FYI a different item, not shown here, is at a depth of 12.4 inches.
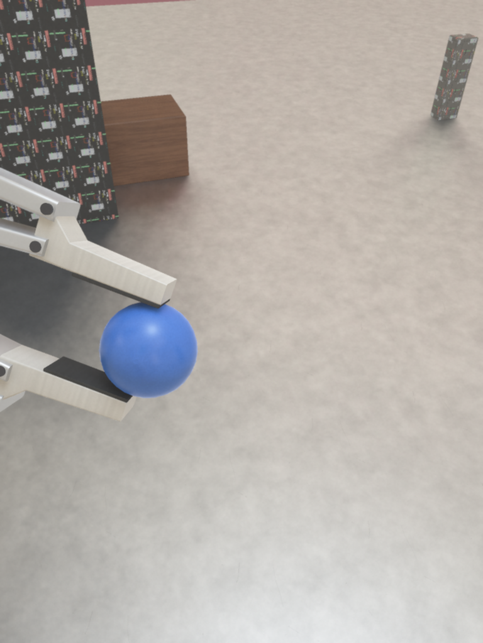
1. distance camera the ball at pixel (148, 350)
Estimated at 8.1 inches.
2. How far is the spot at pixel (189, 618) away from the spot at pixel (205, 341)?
Approximately 27.7 inches.
